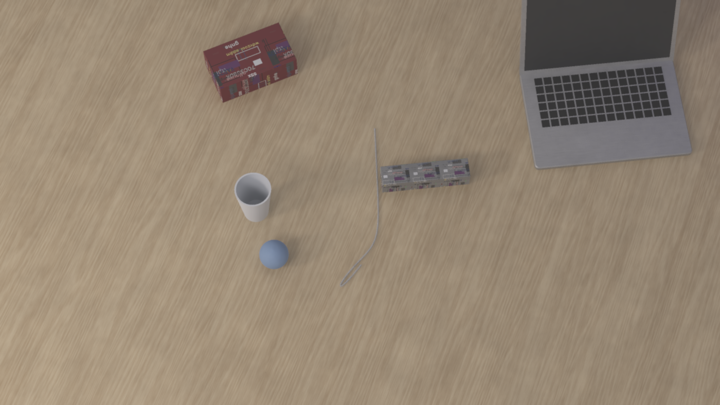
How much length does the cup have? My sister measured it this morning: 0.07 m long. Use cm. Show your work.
Real span = 7.0 cm (given)
So the length is 7.0 cm.
